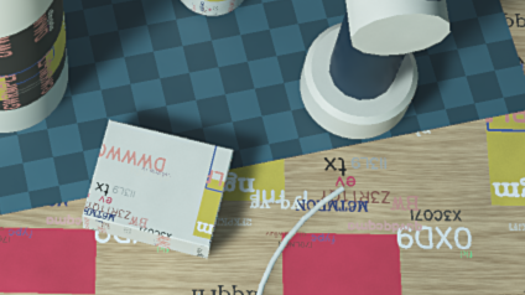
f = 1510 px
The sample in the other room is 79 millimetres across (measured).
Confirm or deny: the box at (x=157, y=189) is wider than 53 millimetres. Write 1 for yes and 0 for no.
1

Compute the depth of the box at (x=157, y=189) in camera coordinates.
994 millimetres or so.

